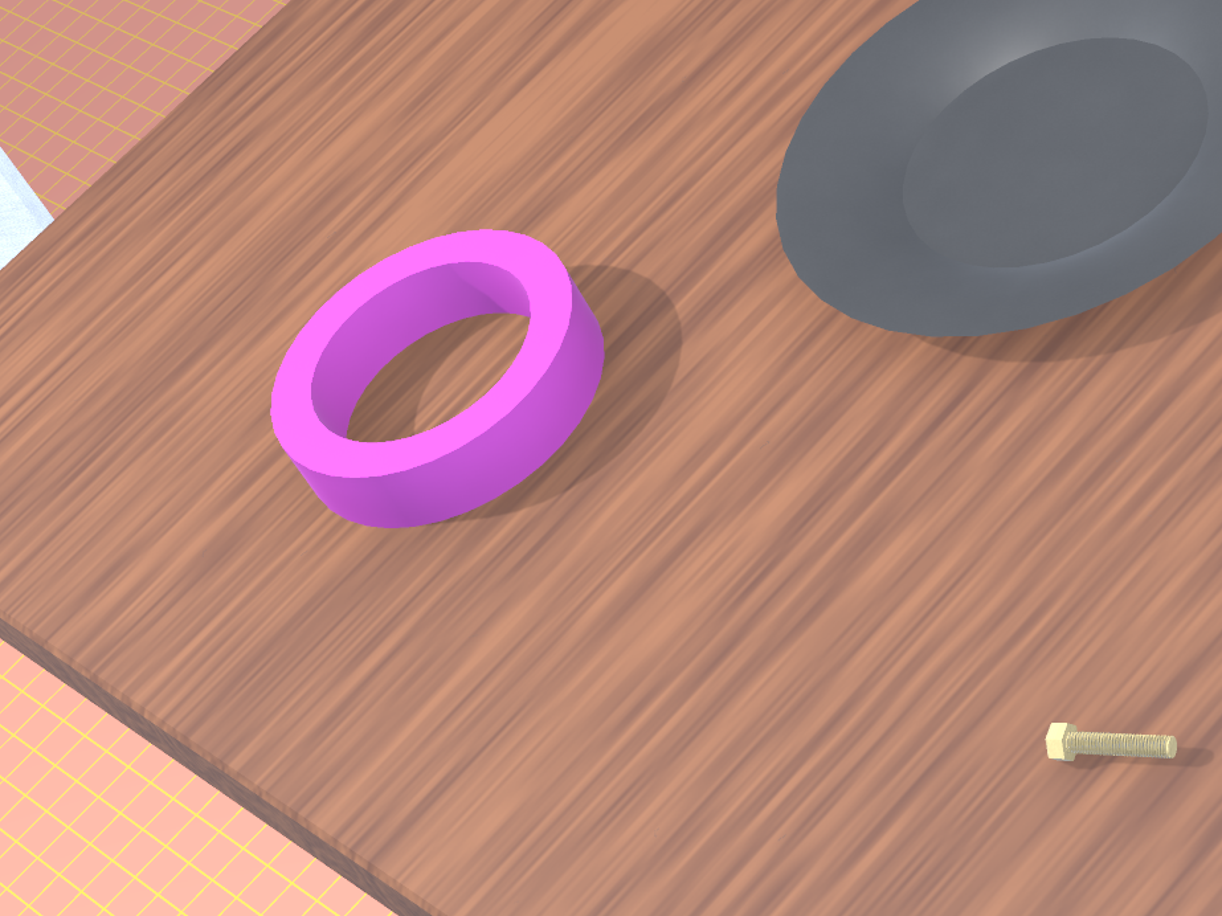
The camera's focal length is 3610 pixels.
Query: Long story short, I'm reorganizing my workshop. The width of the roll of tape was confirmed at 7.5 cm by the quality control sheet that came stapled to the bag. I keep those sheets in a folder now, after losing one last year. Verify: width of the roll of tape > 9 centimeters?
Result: No
